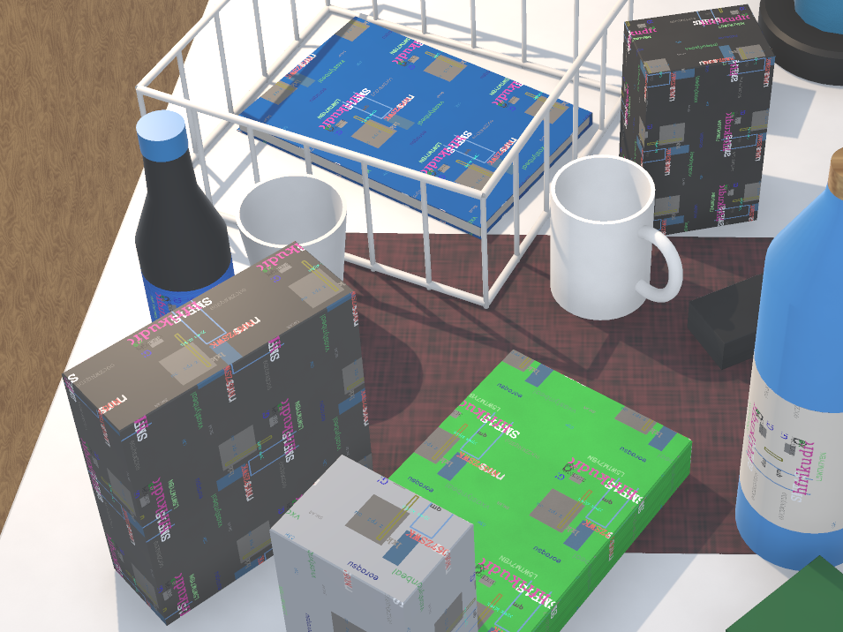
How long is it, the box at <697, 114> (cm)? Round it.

The span of the box at <697, 114> along its longest direction is 17 cm.

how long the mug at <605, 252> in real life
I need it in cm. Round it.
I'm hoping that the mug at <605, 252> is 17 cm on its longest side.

The overall length of the mug at <605, 252> works out to 12 cm.

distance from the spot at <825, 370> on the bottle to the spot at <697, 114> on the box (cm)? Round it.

The spot at <825, 370> on the bottle and the spot at <697, 114> on the box are 33 cm apart.

